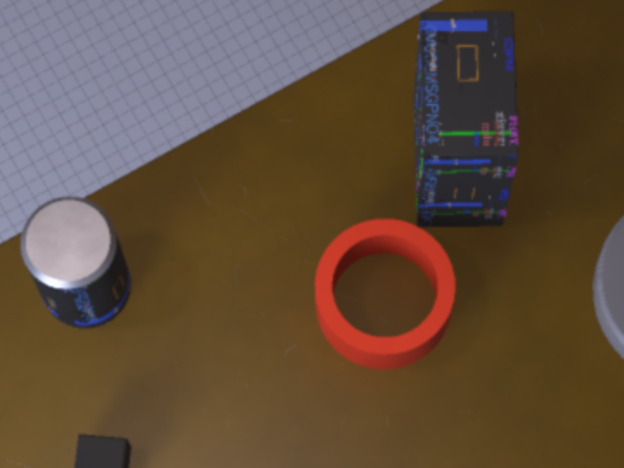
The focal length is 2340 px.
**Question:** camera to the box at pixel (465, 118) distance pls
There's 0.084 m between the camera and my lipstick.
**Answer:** approx. 1.58 m

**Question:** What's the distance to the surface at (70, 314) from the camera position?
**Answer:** approx. 1.67 m

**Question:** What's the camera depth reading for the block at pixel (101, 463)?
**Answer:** approx. 1.65 m

